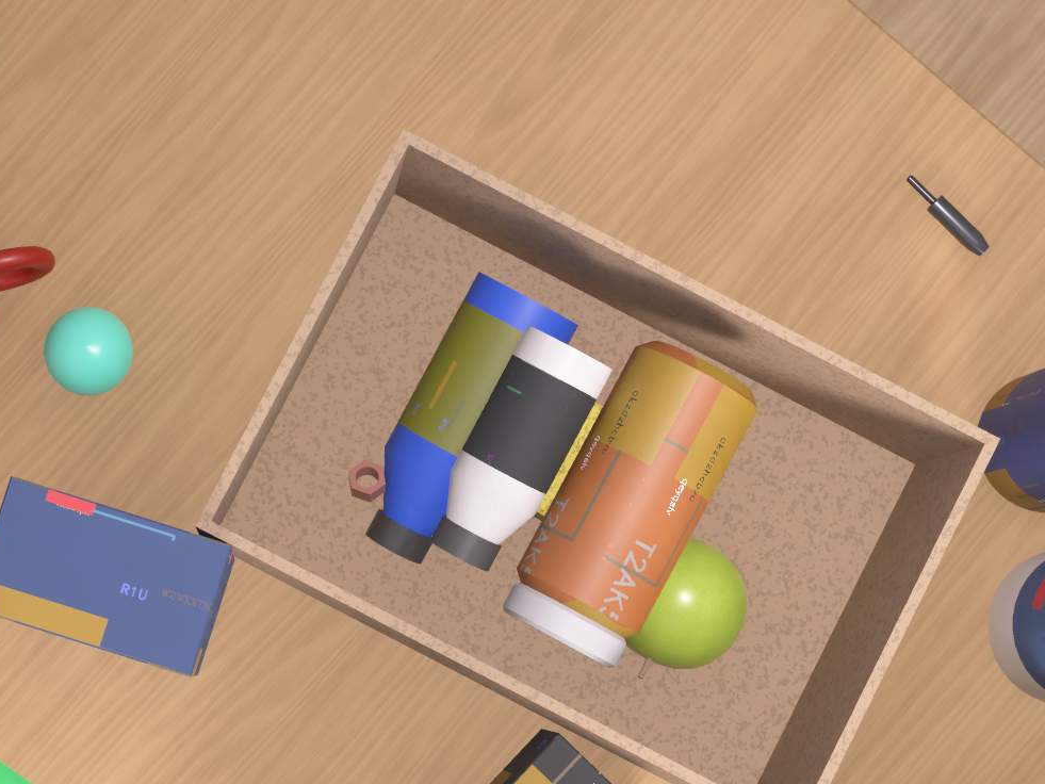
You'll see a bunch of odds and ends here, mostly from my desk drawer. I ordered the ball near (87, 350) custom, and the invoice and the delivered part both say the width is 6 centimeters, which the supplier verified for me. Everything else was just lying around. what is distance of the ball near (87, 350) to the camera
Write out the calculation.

Real size = 6.0 cm, as given
Edges: (44, 351), (132, 351)
Size in the image = 132 - 44 = 88 px
Focal length ≈ 2470 px
Distance = focal length · real size / size in the image = 2470 · 6.0 / 88 = 168.4 cm
